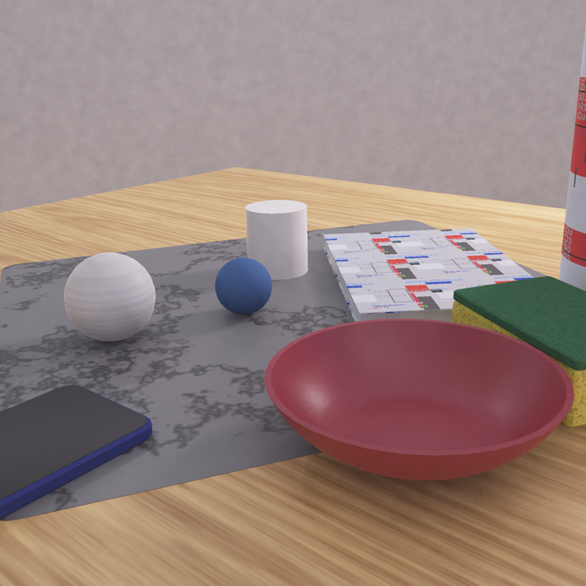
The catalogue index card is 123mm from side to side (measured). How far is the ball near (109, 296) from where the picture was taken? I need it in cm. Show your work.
Actual span ~ 5.5 cm
Opposite edges: (64, 297), (155, 297)
Span in the image = 155 - 64 = 91 px
Focal length ~ 710 px
Depth = focal length * actual span / span in the image = 710 * 5.5 / 91 = 42.9 cm
